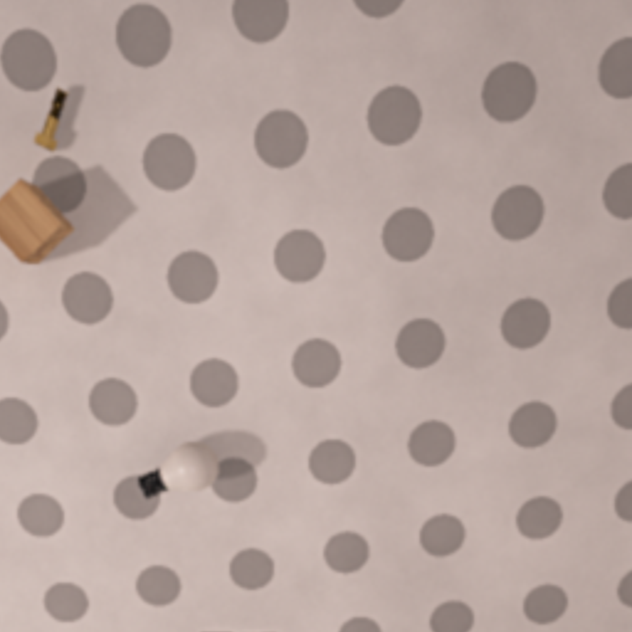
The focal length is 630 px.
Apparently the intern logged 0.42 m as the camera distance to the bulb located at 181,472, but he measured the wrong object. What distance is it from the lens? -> 0.306 m
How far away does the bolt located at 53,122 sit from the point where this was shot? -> 0.308 m
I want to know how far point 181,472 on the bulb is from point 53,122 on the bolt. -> 0.177 m
